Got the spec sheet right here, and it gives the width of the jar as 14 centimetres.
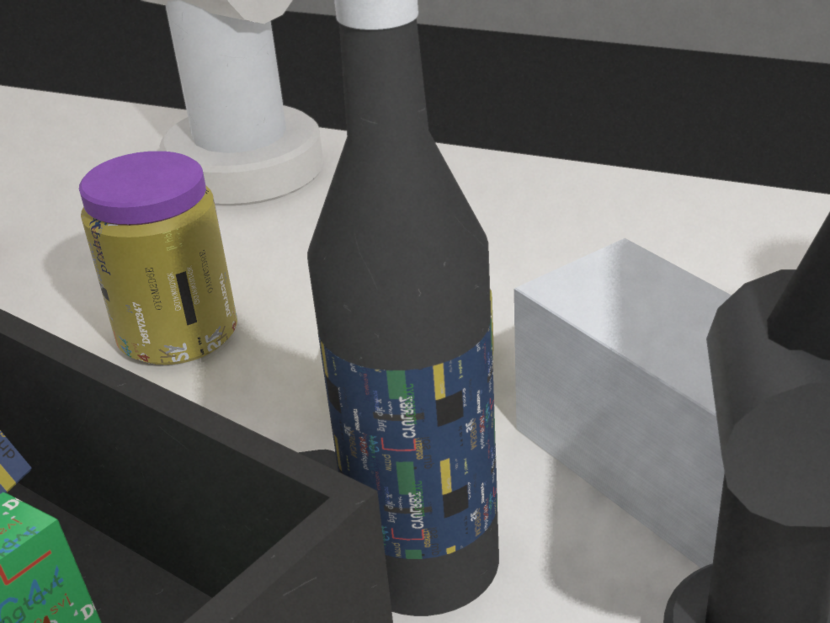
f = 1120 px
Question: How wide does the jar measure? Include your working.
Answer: Physical span = 14.0 cm (from the question)
No estimate is needed, so the answer is 14.0 cm.
